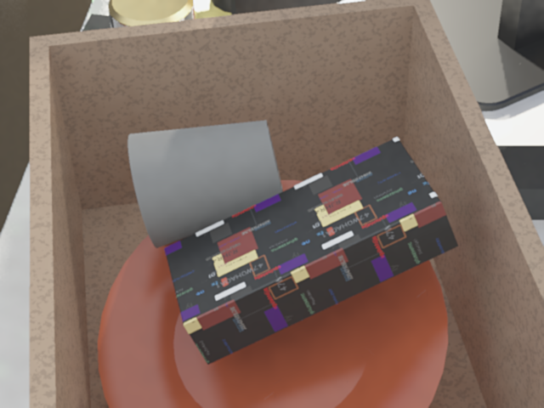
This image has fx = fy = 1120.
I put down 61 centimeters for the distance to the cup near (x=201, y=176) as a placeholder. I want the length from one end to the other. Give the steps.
Distance ≈ 72.7 cm
Opposite edges: (136, 192), (275, 159)
Size in pixels = sqrt((275 - 136)^2 + (192 - 159)^2) = 143 px
True size = distance * size in pixels / focal length = 72.7 * 143 / 1120 = 9.3 cm
